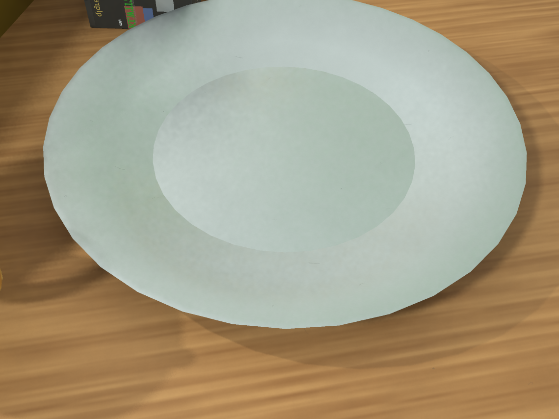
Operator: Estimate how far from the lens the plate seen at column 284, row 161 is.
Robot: It's roughly 36.9 cm from the lens.
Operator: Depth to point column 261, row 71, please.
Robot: 42.1 cm from the camera.
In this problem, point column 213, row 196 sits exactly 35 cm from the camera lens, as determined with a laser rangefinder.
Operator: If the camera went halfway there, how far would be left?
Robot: Going by the figure you gave, it's 17.5 cm.
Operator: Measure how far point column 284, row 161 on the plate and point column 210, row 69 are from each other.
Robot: Straight line: 9.3 cm.
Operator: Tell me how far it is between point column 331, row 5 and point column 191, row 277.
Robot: 23.3 cm
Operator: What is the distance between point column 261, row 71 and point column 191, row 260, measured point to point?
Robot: Straight line: 16.1 cm.
